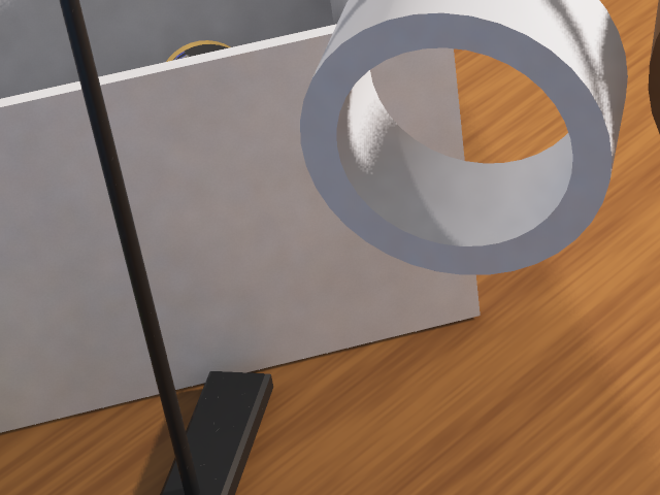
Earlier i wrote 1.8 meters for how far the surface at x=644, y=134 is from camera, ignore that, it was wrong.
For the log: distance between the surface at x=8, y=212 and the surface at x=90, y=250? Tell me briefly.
Close to 0.041 meters.
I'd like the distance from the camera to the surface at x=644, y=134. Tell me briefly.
Maybe 0.934 meters.
